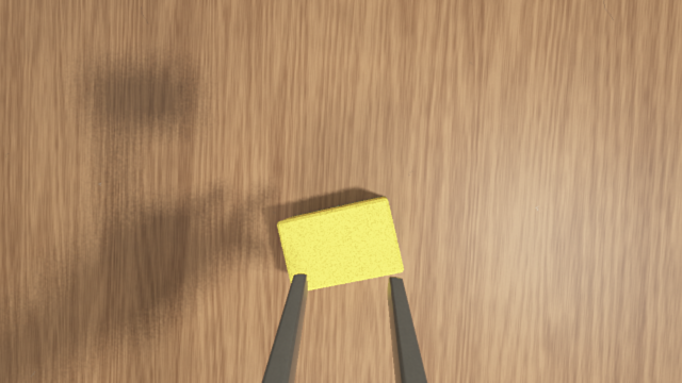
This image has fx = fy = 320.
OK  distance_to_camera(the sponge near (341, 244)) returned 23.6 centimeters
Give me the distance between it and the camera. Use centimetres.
23.6 centimeters from the camera.
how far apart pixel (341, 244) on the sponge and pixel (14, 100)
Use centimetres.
I get 34.7 centimeters.
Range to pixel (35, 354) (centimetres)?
31.6 centimeters from the camera.
